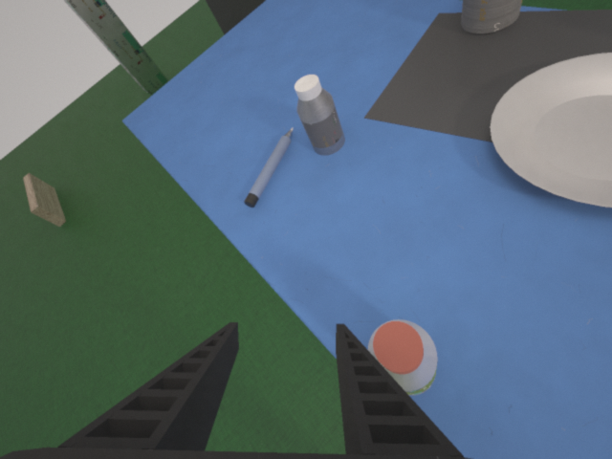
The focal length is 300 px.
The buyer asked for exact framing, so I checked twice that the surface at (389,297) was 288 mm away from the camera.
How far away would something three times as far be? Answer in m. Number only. 0.864
